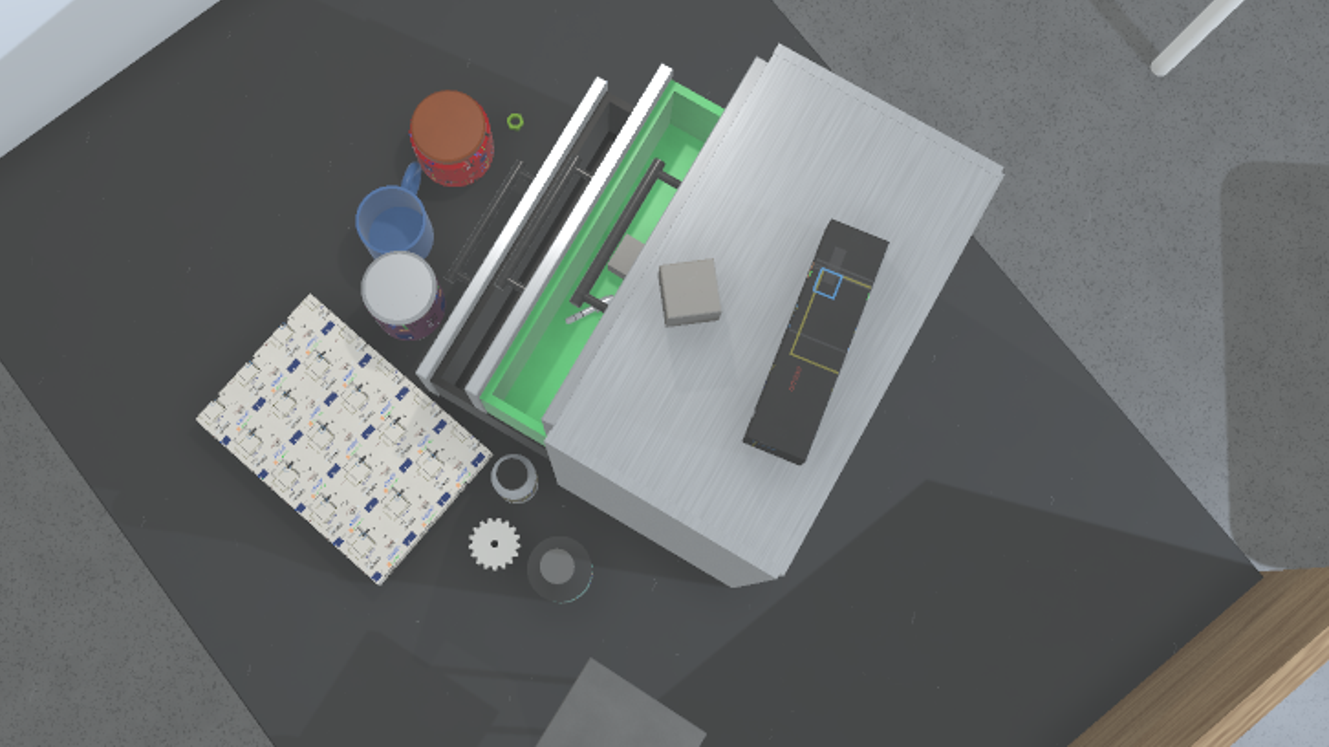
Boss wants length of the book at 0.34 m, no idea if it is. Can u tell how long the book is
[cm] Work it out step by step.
Depth ≈ 177.7 cm
Edges: (251, 358), (434, 518)
Span in pixels = sqrt((434 - 251)^2 + (518 - 358)^2) = 243 px
Focal length ≈ 1770 px
Actual span = depth * span in pixels / focal length = 177.7 * 243 / 1770 = 24.4 cm
